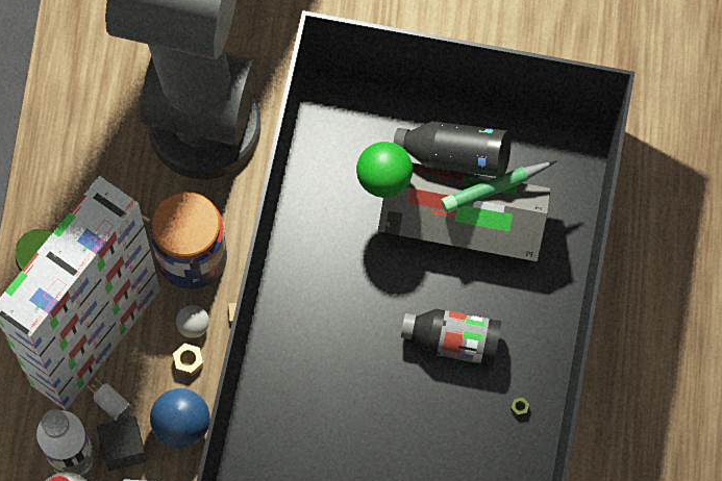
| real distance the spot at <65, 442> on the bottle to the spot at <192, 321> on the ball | 0.8 feet |
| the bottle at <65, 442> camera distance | 7.7 feet |
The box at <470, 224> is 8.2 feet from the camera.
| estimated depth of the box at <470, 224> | 8.2 feet |
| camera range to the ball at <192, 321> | 8.2 feet |
